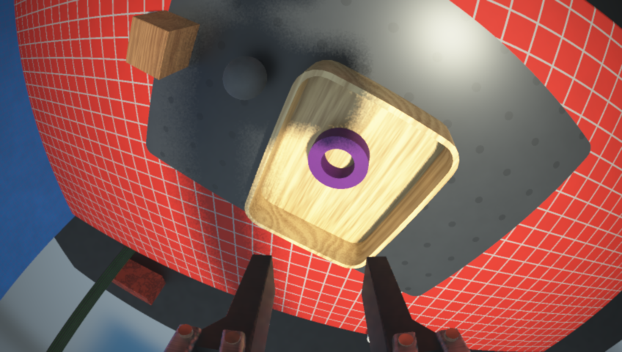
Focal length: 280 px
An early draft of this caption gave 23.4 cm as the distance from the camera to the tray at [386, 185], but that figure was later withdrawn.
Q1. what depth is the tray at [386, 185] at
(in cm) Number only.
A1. 28.3

